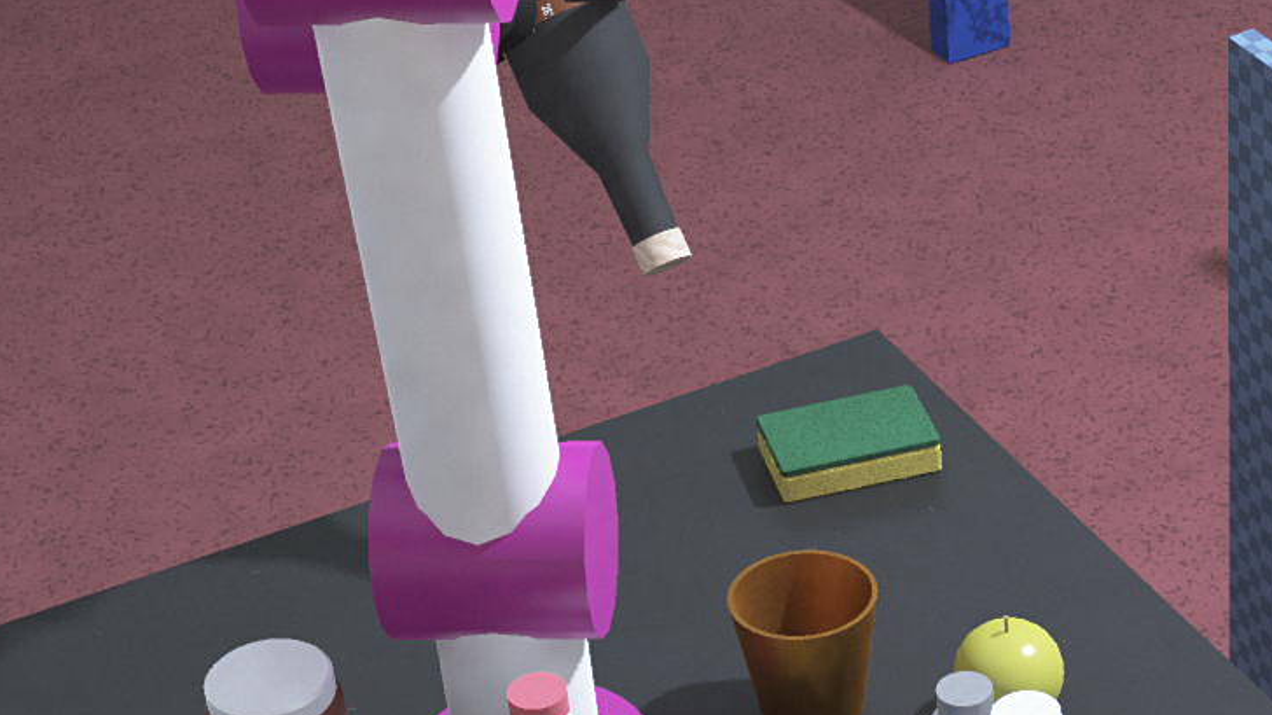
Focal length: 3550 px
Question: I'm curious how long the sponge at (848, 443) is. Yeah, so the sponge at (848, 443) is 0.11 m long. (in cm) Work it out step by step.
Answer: Physical span ≈ 11.0 cm (from the question)
There's nothing to calculate: the length is 11.0 cm.
